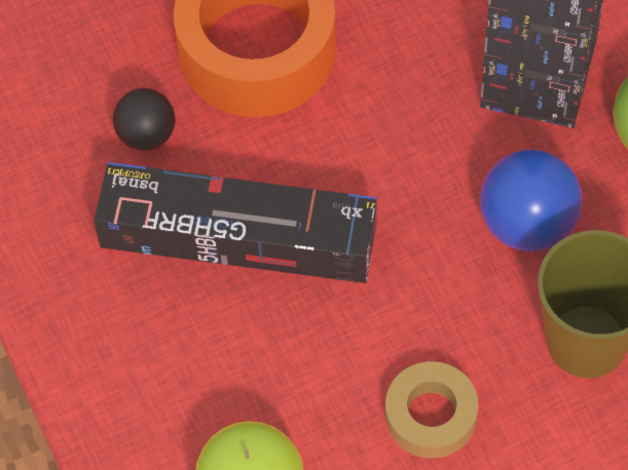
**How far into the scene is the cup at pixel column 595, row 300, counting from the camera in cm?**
151 centimeters

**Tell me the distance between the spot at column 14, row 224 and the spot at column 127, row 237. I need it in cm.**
9 centimeters

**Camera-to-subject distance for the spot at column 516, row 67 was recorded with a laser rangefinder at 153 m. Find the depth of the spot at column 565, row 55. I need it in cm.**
150 centimeters

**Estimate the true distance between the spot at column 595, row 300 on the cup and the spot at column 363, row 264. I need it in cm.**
16 centimeters

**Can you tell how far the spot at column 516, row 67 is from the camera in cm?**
That 153 m doesn't fit this picture. I'd estimate 153 centimeters.

